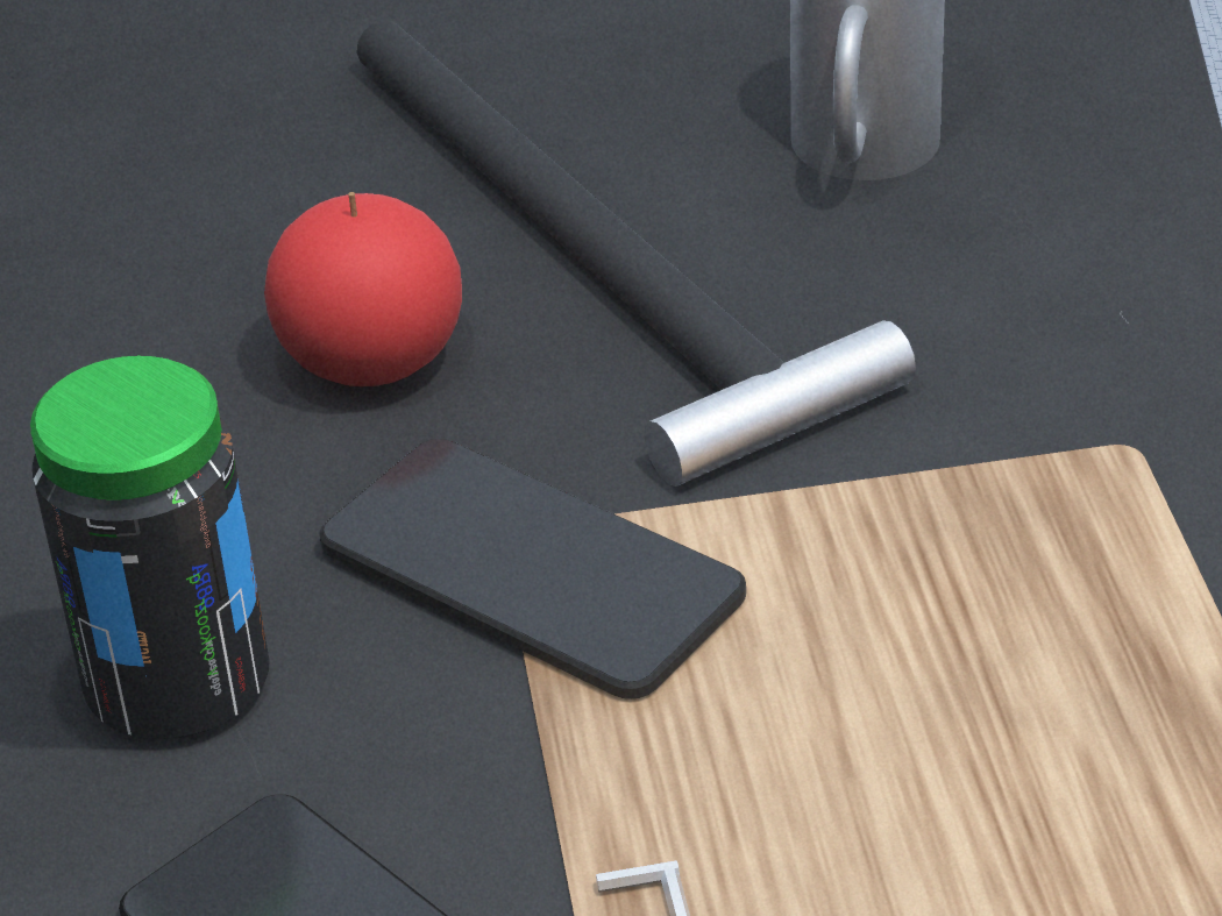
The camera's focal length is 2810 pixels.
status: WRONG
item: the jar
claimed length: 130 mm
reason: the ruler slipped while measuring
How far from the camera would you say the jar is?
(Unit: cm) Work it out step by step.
Real size ≈ 13.4 cm
Edge pixels: (115, 359), (179, 735)
Size in the image = √((179 − 115)² + (735 − 359)²) = 381 px
Depth = focal length × real size ÷ size in the image = 2810 × 13.4 ÷ 381 = 98.8 cm
